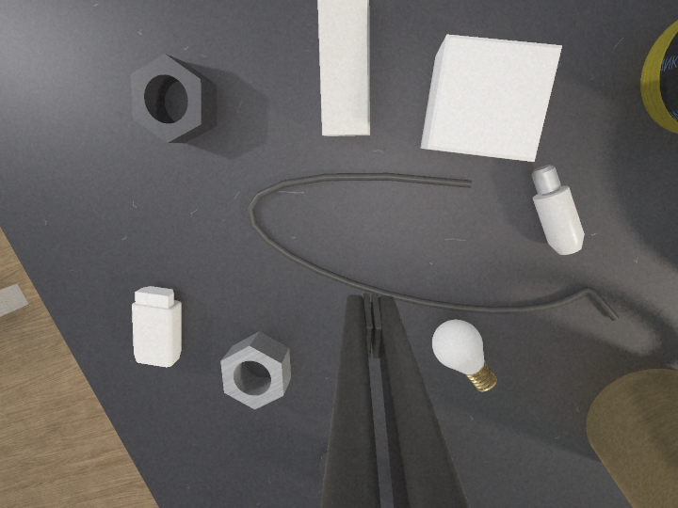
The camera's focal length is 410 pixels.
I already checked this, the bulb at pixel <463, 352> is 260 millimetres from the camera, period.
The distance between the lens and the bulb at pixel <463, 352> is 260 millimetres.
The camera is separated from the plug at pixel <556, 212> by 244 millimetres.
